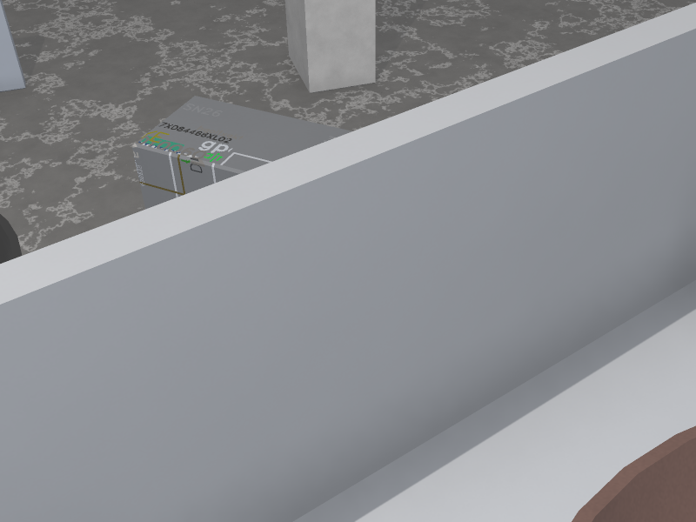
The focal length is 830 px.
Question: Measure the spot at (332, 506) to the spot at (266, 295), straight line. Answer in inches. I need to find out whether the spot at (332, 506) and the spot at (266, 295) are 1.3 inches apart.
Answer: 3.6 inches

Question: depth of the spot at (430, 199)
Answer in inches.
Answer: 8.2 inches

